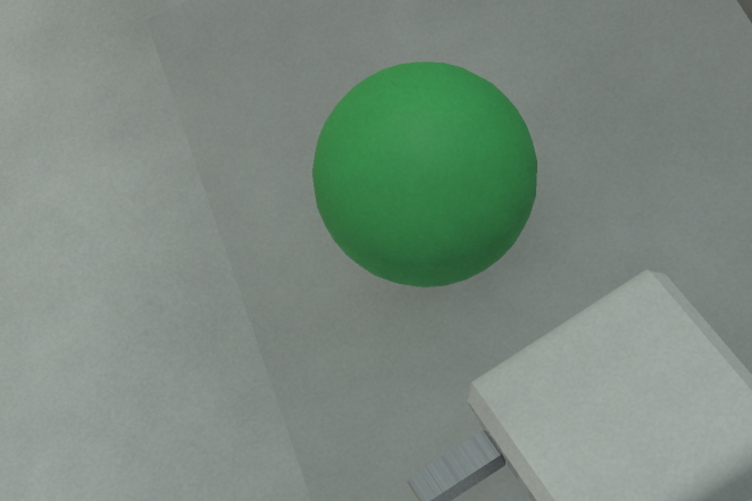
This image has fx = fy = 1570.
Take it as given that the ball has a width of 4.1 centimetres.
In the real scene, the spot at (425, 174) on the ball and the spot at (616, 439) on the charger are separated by 5.7 centimetres, point to point.
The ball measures 4.1 centimetres across.
